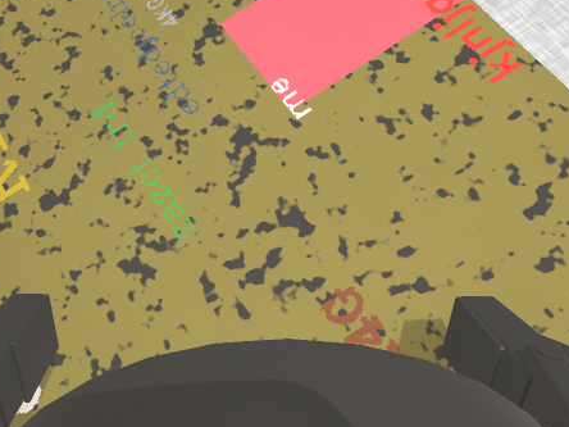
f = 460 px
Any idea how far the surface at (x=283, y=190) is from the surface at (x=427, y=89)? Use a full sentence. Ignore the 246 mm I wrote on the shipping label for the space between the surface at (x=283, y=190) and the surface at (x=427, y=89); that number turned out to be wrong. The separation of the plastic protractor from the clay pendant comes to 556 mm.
Between the surface at (x=283, y=190) and the surface at (x=427, y=89), the distance is 59 mm.
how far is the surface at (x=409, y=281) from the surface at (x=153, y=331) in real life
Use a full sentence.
The surface at (x=153, y=331) and the surface at (x=409, y=281) are 80 mm apart.
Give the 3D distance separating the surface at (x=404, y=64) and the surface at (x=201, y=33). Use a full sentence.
As the crow flies, the surface at (x=404, y=64) to the surface at (x=201, y=33) is 74 mm.
